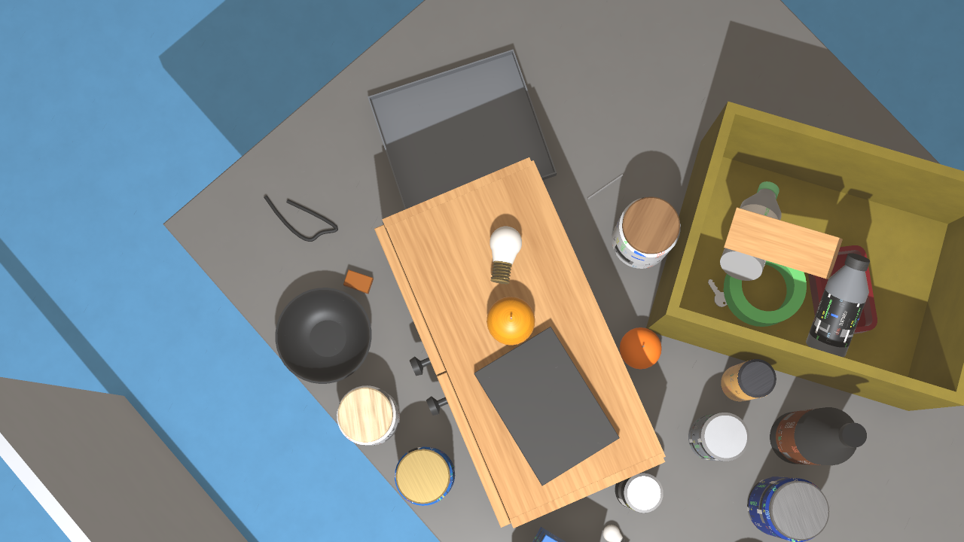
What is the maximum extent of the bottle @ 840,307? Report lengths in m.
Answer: 0.14
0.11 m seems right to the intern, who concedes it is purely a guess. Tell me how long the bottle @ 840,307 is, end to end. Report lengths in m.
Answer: 0.14
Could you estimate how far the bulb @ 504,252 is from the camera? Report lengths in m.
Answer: 1.64
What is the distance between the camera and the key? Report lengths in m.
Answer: 1.86
